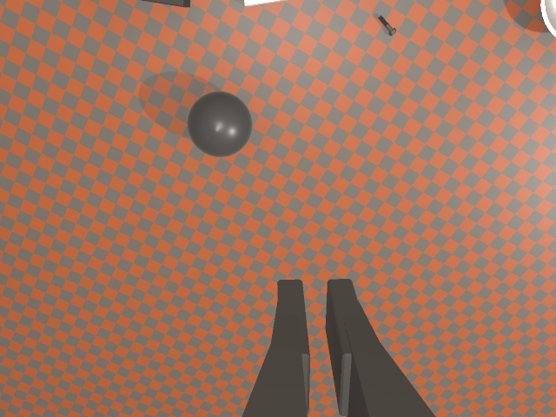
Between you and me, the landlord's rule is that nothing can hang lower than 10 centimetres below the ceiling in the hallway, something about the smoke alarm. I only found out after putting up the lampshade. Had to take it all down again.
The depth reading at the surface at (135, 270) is 49.1 centimetres.
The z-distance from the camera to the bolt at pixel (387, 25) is 38.9 centimetres.
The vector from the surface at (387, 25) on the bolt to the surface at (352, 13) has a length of 3.2 centimetres.
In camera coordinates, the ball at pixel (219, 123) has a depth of 37.2 centimetres.
